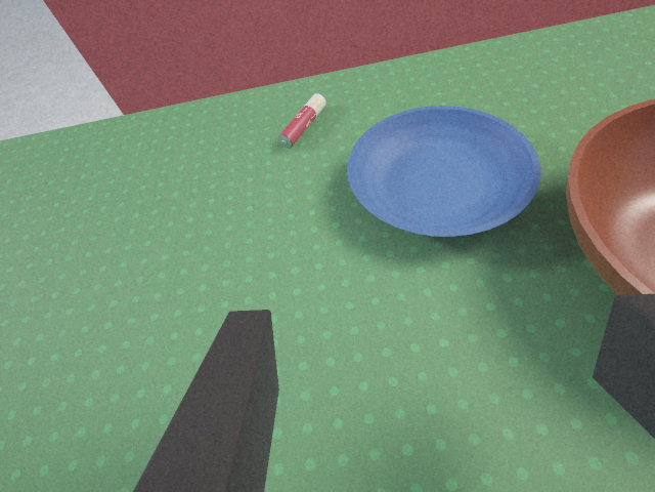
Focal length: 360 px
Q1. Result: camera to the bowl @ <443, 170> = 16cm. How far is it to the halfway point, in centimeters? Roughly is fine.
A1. 8cm

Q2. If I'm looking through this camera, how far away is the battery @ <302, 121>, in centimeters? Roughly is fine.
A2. approx. 19cm

